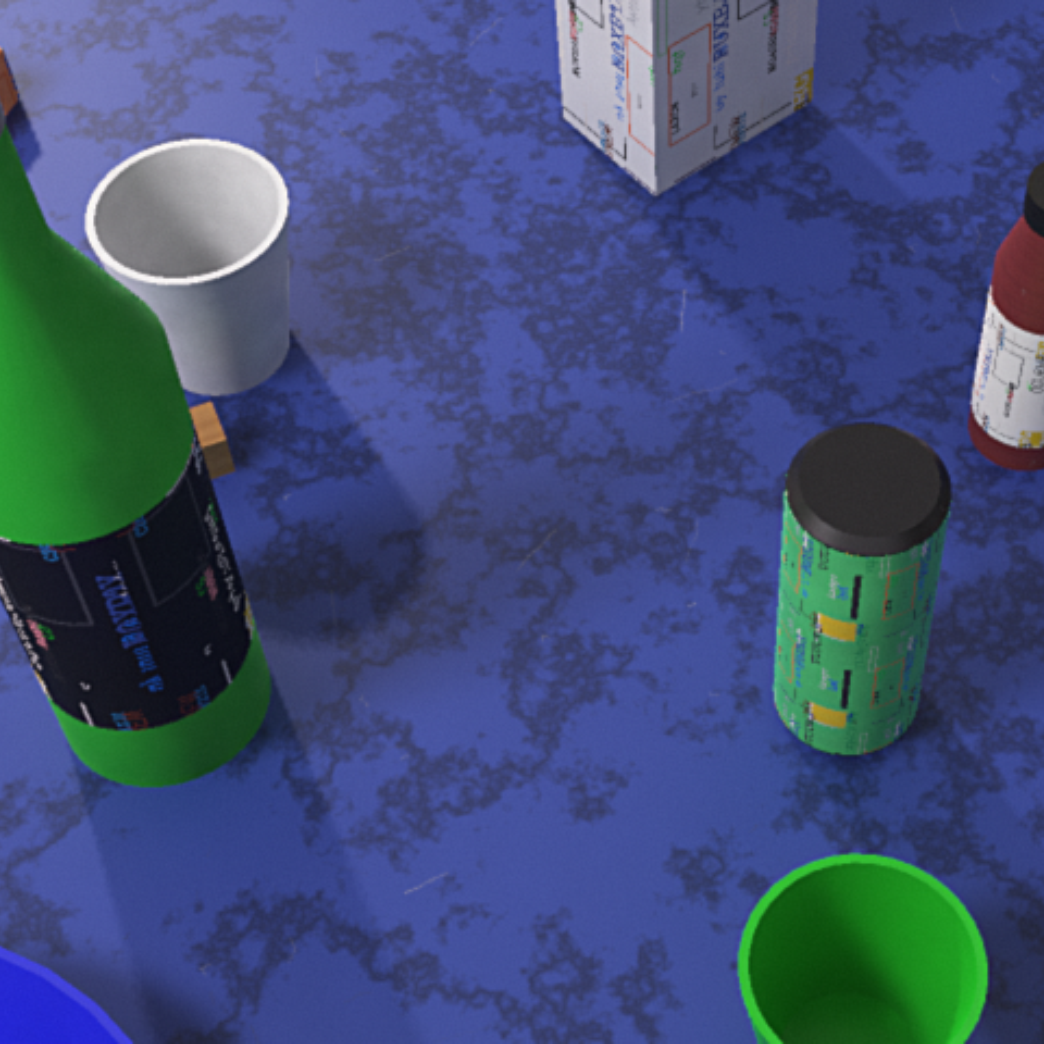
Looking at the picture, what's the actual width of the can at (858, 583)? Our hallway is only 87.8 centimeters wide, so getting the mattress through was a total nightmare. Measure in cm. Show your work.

Distance from the camera ≈ 69.9 cm
Endpoints: (781, 576), (934, 601)
Size in pixels = √((934 - 781)² + (601 - 576)²) = 155 px
Focal length ≈ 2130 px
Real size = distance from the camera × size in pixels / focal length = 69.9 × 155 / 2130 = 5.1 cm
